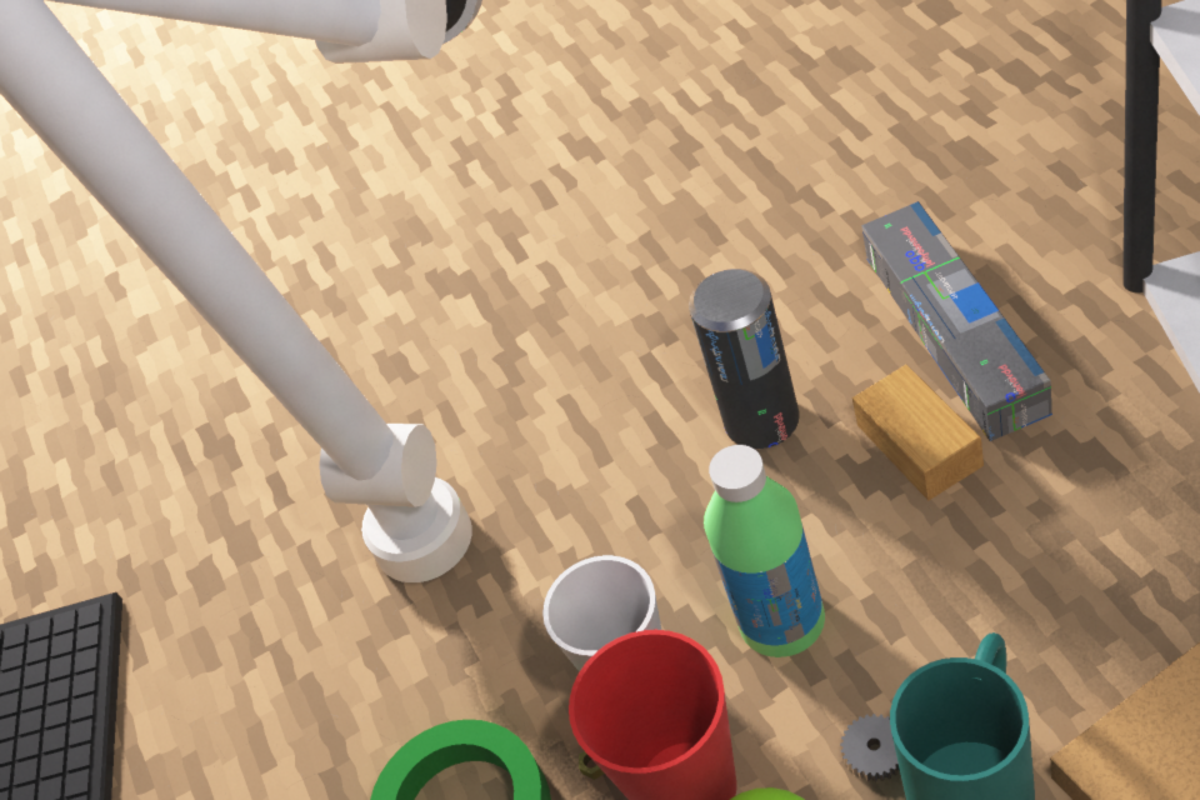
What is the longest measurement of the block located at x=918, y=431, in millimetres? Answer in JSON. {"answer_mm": 86}
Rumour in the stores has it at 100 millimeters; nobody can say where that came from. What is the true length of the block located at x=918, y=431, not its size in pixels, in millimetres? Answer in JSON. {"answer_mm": 86}
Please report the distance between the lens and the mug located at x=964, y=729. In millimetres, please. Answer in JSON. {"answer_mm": 905}
